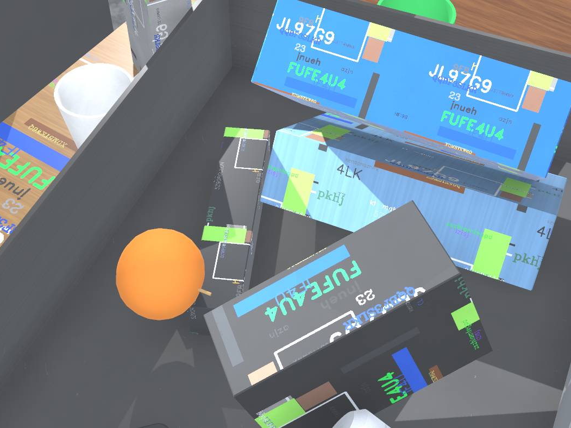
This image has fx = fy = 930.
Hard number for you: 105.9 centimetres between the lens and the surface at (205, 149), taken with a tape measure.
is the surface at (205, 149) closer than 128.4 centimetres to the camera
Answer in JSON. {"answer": true}
